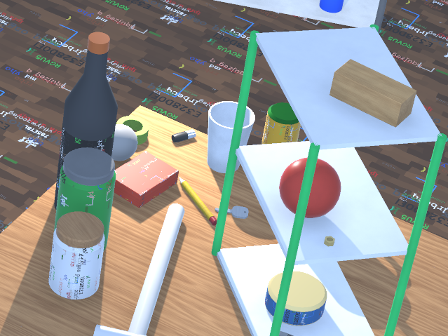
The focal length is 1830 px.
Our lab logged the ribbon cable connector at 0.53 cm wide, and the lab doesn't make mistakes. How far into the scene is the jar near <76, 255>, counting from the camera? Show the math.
Actual size ≈ 6.8 cm
Endpoints: (52, 252), (101, 258)
Size in pixels = √((101 - 52)² + (258 - 252)²) = 49 px
Distance = focal length · actual size / size in pixels = 1830 · 6.8 / 49 = 254.0 cm
